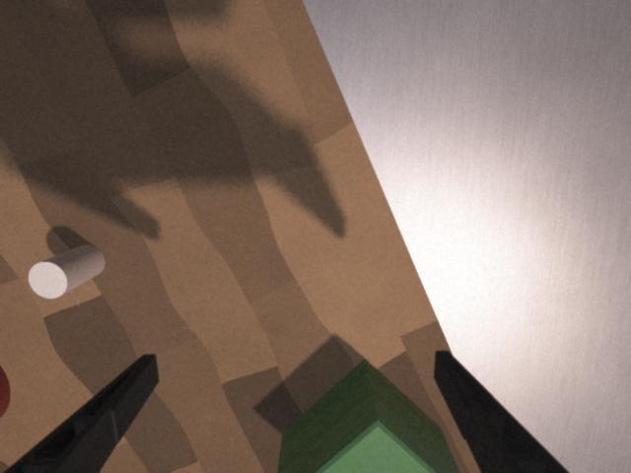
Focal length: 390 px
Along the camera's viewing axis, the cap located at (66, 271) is 6.3 in out.
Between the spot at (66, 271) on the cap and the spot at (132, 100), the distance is 3.1 in.
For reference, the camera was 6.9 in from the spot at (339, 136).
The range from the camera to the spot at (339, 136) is 6.9 in.
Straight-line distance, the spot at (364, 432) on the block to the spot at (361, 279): 2.6 in.
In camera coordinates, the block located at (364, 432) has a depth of 6.1 in.
